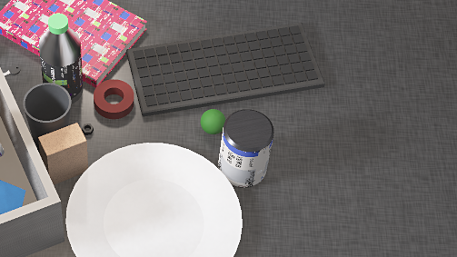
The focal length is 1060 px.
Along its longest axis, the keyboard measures 30 cm.
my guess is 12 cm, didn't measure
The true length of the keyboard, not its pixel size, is 30 cm.
